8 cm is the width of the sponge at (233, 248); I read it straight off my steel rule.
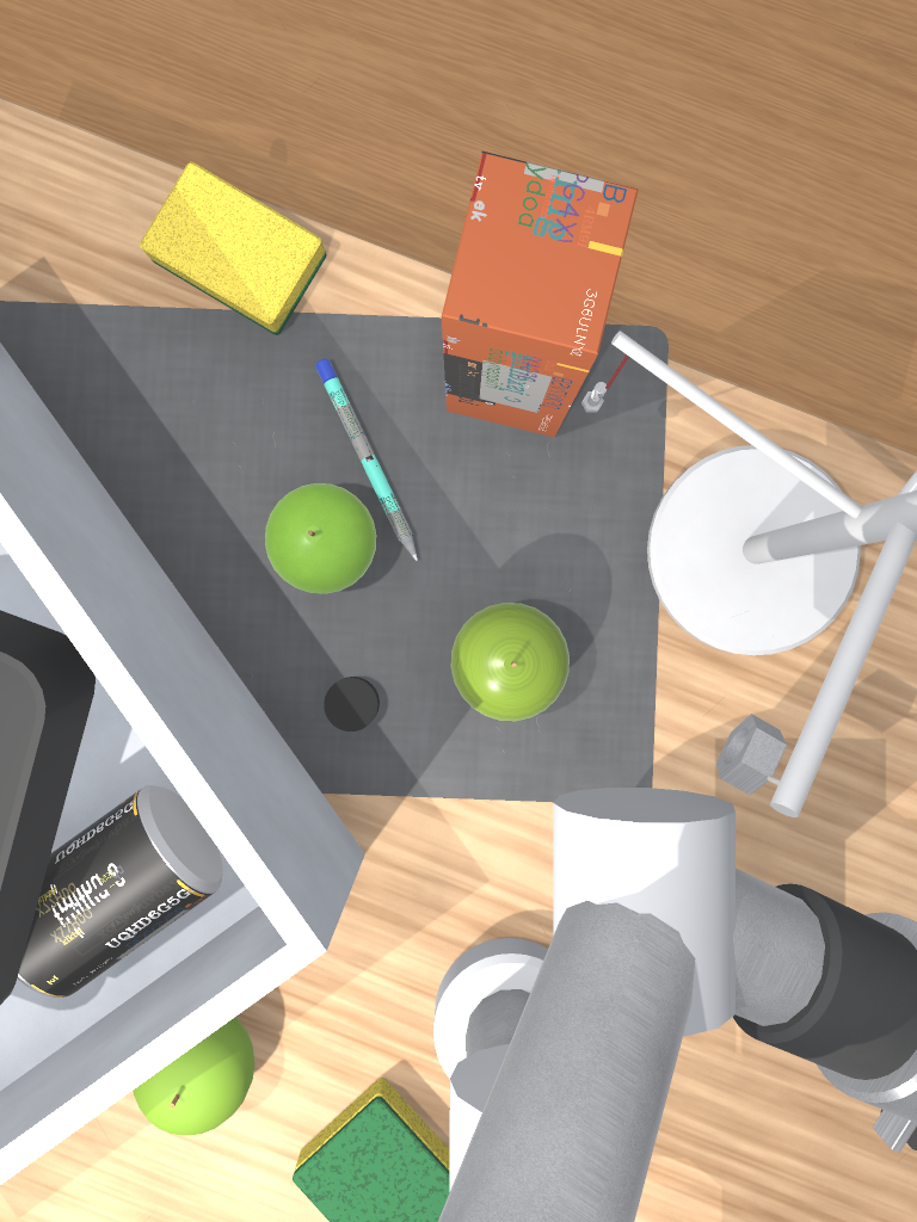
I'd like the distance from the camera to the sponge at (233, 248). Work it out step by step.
True span = 8.0 cm (from the question)
Endpoints: (206, 294), (261, 202)
Span in pixels = √((261 − 206)² + (294 − 202)²) = 107 px
Focal length ≈ 930 px
Depth = focal length × true span / span in pixels = 930 × 8.0 / 107 = 69.5 cm
